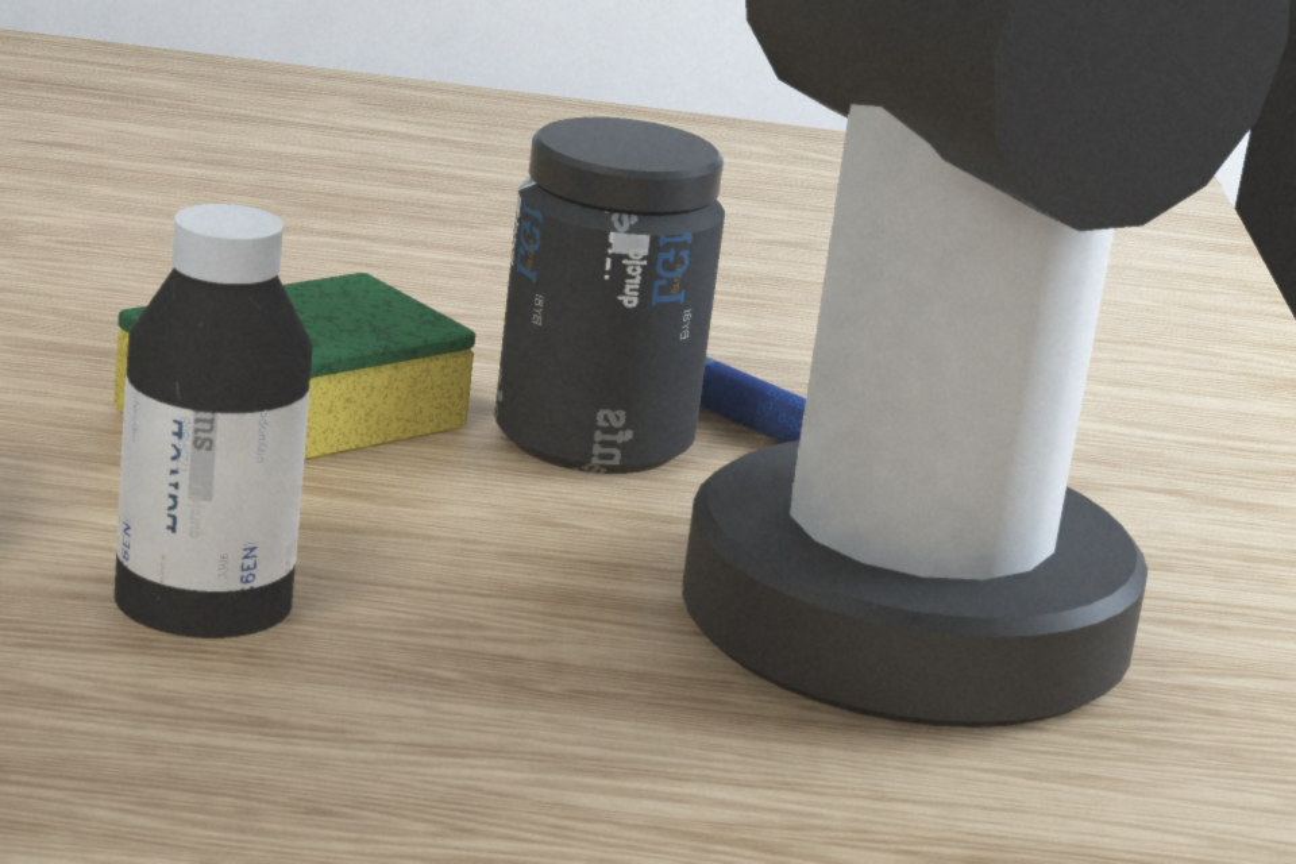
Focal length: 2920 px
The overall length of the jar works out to 5 inches.
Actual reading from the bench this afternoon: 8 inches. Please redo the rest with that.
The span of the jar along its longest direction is 8 inches.
